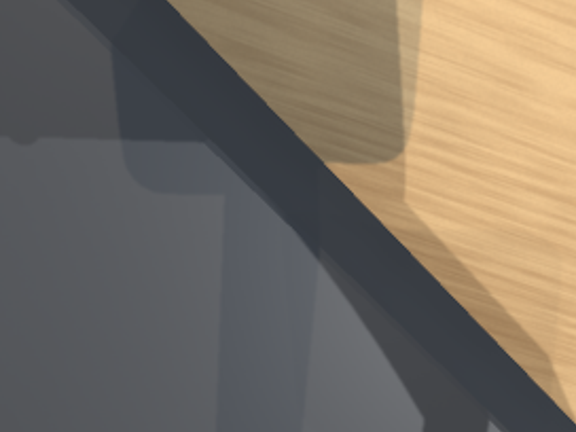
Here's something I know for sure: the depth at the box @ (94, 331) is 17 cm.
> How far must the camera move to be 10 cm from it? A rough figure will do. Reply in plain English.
Going by the figure you gave, it's 7 cm.
